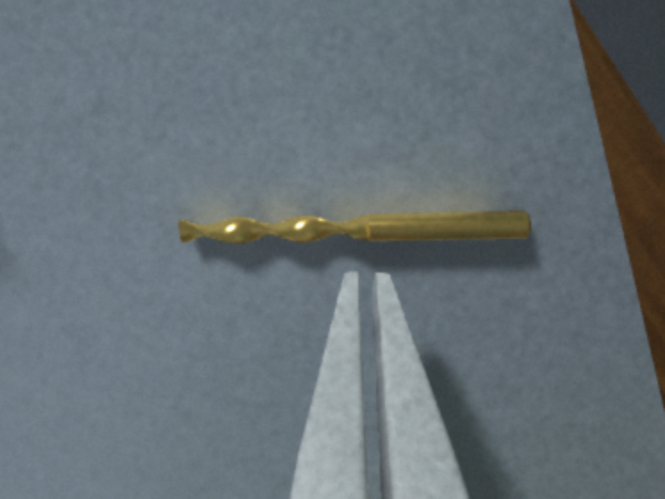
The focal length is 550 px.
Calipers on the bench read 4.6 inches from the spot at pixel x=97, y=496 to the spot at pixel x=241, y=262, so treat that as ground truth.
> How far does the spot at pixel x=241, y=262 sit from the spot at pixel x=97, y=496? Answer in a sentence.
The vector from the spot at pixel x=97, y=496 to the spot at pixel x=241, y=262 has a length of 4.6 inches.
